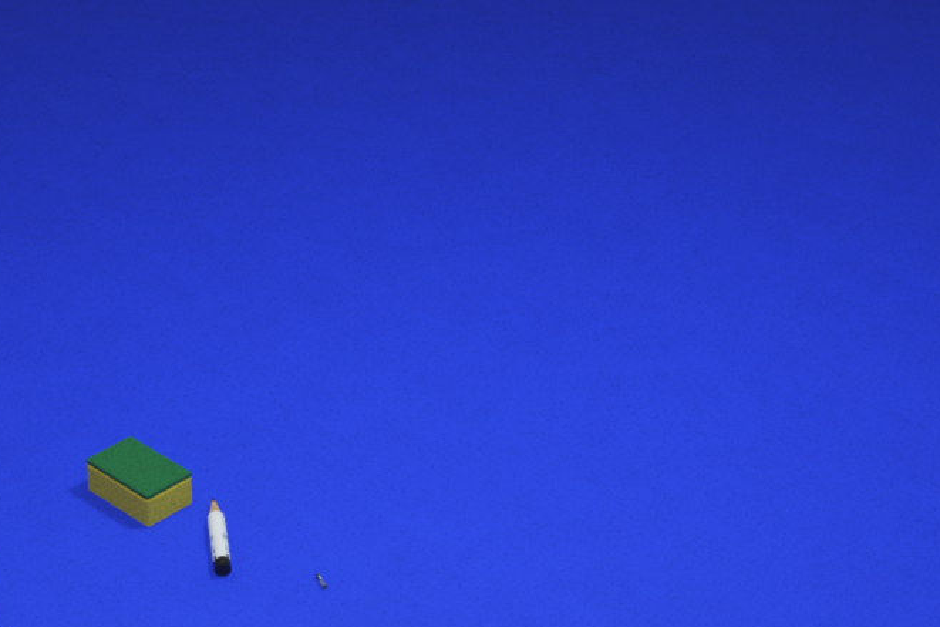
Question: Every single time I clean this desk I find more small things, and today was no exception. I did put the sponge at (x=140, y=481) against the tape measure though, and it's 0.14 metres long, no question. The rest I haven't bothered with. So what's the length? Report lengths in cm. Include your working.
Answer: Real size ≈ 14.0 cm (given)
No estimate is needed, so the answer is 14.0 cm.
